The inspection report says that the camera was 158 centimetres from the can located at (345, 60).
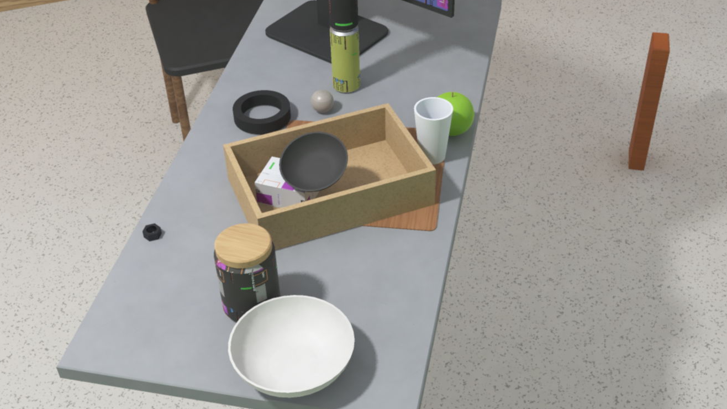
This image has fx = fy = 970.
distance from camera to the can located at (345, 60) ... 158 centimetres
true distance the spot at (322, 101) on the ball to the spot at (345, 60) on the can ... 8 centimetres
